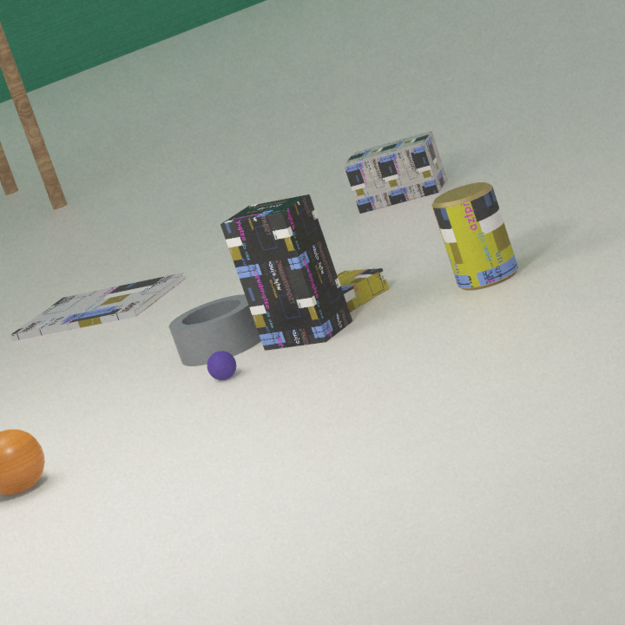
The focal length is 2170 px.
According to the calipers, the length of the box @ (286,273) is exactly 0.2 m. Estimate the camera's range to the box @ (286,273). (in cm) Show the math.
Physical span ≈ 20.0 cm (your figure)
Edge pixels: (262, 203), (311, 344)
Span in the image = √((311 − 262)² + (344 − 203)²) = 149 px
Distance = focal length × physical span / span in the image = 2170 × 20.0 / 149 = 291.3 cm
